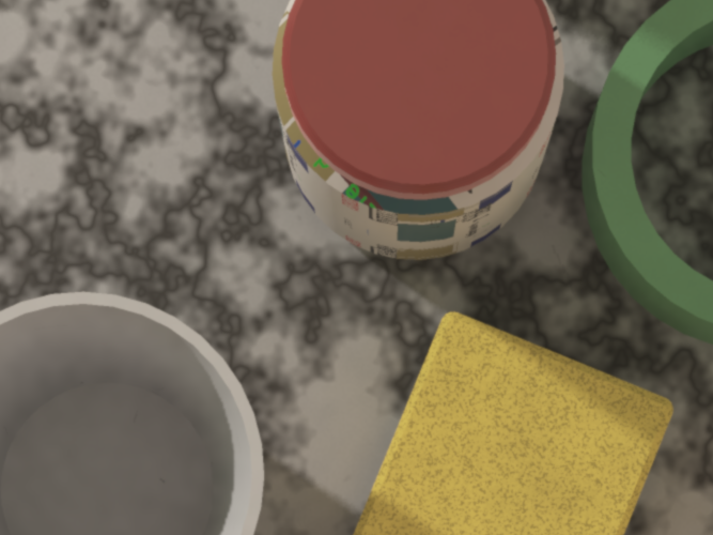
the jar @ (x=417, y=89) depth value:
83cm.
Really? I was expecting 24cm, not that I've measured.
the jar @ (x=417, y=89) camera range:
83cm.
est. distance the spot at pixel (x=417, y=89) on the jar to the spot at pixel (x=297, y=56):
3cm.
